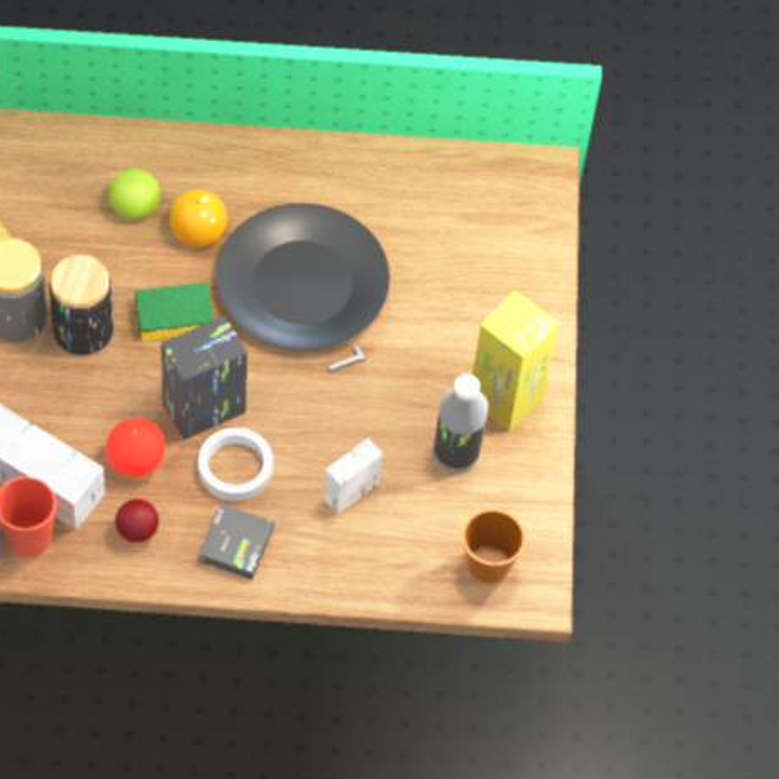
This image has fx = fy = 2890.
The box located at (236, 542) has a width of 0.08 m.
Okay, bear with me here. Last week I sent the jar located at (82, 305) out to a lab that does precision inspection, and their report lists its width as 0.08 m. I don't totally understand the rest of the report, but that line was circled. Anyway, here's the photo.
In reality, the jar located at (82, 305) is 0.08 m wide.
